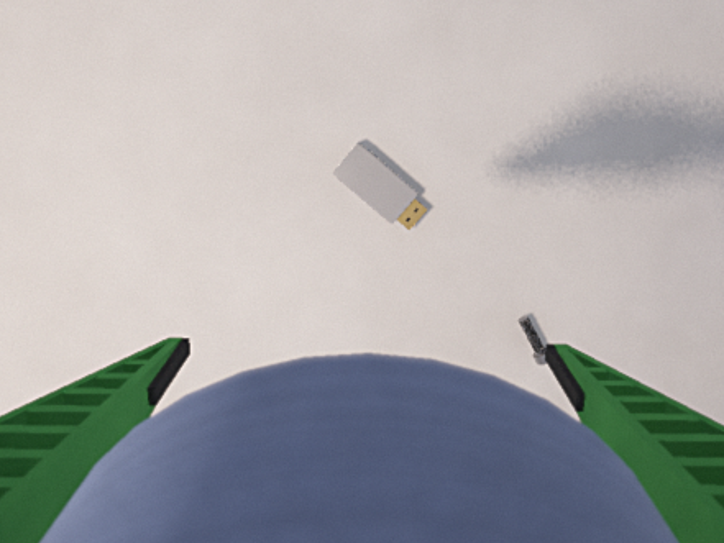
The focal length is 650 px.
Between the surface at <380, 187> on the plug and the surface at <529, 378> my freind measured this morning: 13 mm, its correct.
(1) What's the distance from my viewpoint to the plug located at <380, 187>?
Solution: 32 centimeters, roughly.
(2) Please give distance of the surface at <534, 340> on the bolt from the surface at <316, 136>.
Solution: It's about 15.4 centimeters.
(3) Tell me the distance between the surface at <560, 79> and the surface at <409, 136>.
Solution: Roughly 8 centimeters in a straight line.
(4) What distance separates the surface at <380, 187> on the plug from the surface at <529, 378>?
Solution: 13 mm can't be right. It looks like about 13.3 centimeters.
